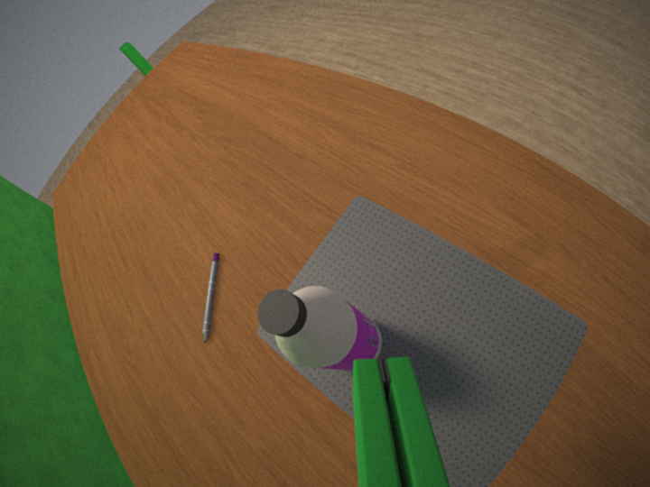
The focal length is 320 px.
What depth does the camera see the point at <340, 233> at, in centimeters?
42 centimeters.

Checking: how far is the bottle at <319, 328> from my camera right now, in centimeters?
21.8 centimeters.

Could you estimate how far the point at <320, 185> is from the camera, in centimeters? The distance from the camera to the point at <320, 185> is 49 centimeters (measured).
49 centimeters.

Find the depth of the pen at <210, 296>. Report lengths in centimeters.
47 centimeters.

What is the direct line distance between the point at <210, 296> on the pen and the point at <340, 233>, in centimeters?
22 centimeters.

